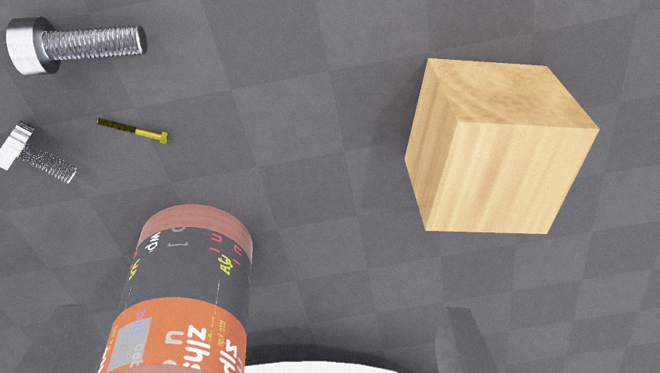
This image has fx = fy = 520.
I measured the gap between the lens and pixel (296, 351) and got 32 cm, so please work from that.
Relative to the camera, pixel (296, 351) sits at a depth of 32 cm.
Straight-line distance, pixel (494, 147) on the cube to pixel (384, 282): 13 cm.
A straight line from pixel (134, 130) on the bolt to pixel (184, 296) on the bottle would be 7 cm long.
